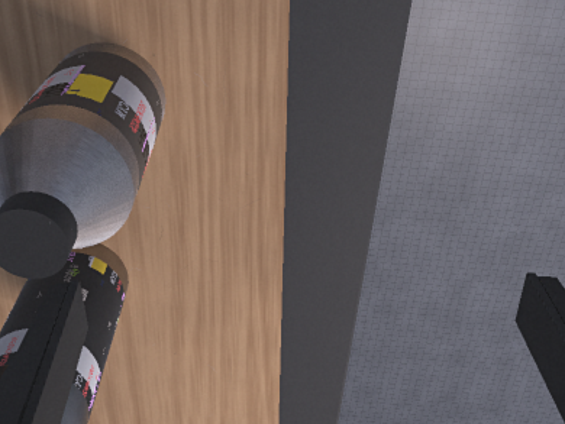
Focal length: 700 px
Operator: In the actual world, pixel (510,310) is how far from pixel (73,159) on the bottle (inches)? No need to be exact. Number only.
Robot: 54
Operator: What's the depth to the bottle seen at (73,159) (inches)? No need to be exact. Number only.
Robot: 10
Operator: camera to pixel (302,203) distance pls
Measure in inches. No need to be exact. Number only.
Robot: 16
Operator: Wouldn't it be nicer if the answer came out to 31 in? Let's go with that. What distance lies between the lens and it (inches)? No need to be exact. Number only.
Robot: 16
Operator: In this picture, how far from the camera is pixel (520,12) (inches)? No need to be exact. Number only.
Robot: 46
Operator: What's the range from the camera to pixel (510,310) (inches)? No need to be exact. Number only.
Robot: 59
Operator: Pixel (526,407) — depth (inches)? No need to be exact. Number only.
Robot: 64
